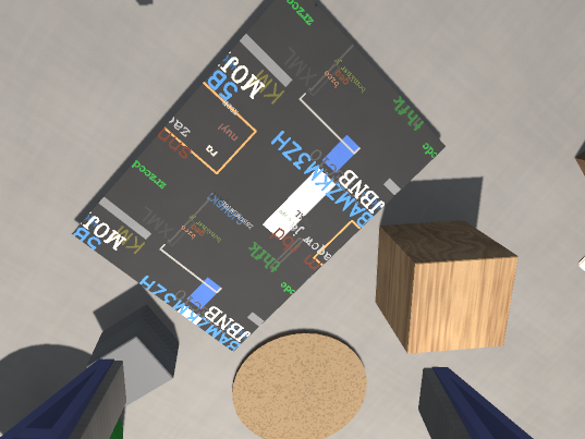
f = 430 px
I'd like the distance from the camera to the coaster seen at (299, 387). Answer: 33.1 centimetres
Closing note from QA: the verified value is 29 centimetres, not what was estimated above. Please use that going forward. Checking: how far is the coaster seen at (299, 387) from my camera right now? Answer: 29 centimetres
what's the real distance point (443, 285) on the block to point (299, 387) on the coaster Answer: 12.6 centimetres
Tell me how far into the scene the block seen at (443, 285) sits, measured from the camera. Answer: 22 centimetres
